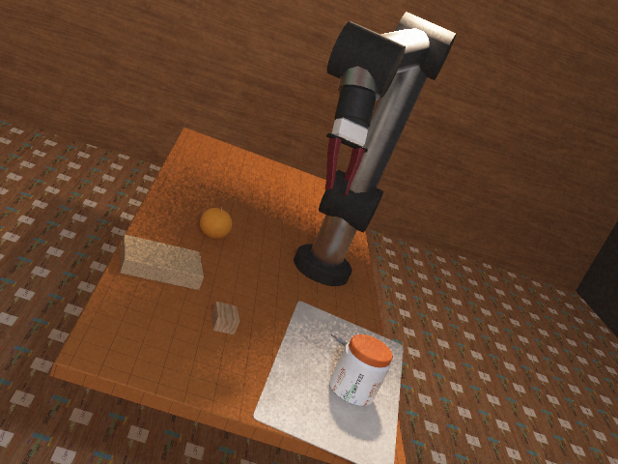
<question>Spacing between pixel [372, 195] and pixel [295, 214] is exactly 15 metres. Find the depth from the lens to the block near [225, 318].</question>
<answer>1.42 metres</answer>
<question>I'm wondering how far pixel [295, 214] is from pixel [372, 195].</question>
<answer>15 metres can't be right. It looks like about 0.43 metres.</answer>
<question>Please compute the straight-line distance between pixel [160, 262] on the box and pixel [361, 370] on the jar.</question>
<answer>0.46 metres</answer>
